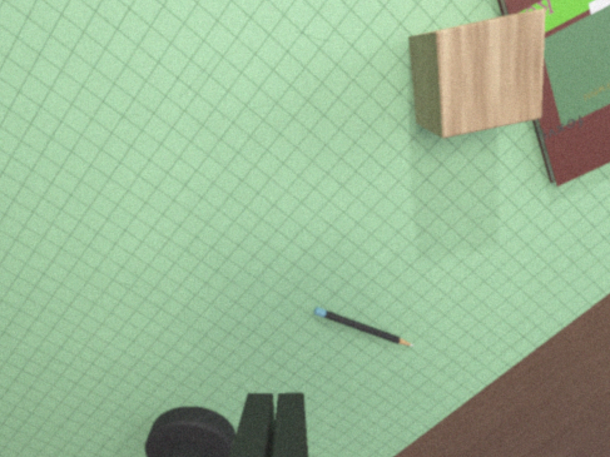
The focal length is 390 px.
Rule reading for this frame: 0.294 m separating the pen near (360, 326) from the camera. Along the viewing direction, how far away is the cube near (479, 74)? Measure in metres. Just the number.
0.181
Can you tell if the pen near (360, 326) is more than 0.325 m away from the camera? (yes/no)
no
